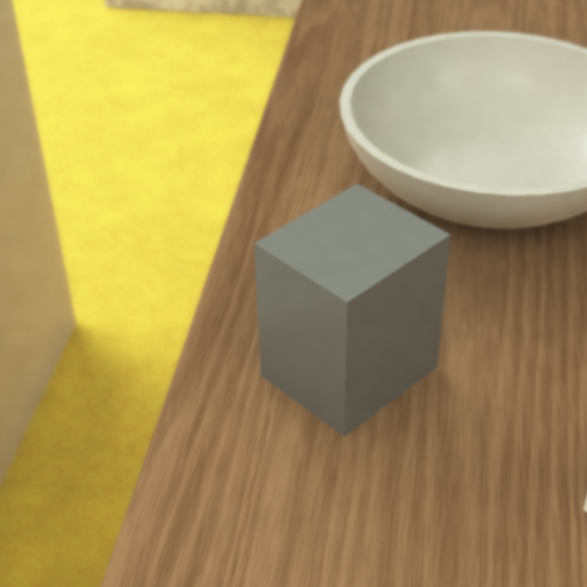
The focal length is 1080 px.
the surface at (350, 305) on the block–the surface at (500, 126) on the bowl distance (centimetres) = 15.1
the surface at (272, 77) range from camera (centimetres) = 169.9
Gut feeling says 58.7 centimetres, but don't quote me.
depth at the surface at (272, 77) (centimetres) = 169.9
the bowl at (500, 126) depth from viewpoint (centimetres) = 36.6
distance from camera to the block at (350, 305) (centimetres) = 23.9
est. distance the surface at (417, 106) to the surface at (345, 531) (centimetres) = 17.1
